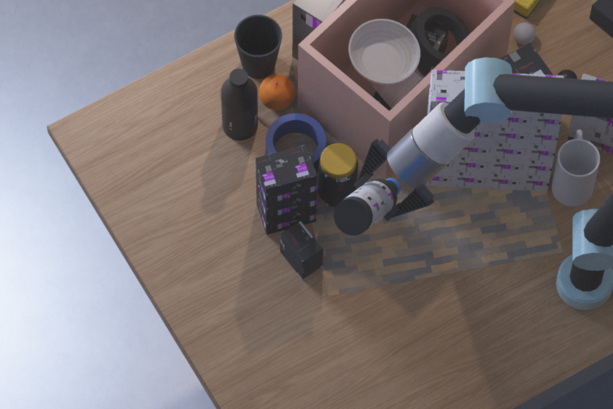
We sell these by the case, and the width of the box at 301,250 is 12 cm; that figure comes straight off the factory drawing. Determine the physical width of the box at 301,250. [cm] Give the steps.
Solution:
True span ≈ 12.0 cm (as stated)
Answer: 12.0 cm
